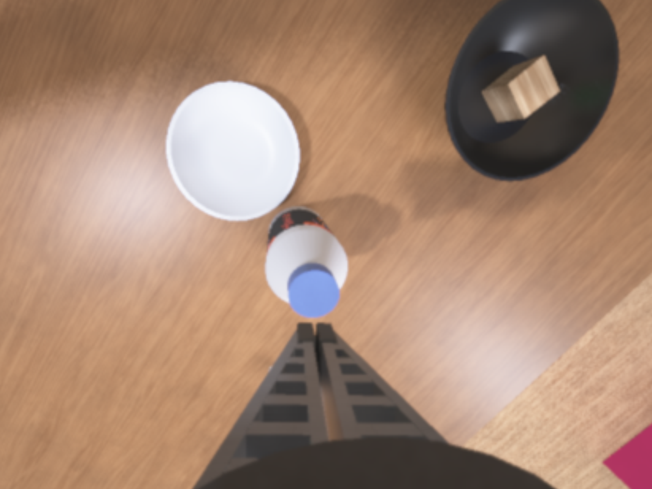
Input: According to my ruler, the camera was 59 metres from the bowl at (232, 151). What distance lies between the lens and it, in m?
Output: Roughly 0.255 metres. The 59 metres figure must have the wrong number or unit.
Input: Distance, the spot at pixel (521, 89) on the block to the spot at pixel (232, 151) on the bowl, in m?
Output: 0.236 metres
